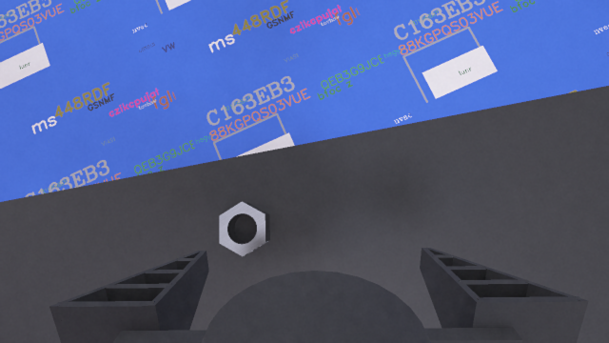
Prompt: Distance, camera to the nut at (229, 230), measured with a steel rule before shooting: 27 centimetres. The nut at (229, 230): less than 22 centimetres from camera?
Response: no

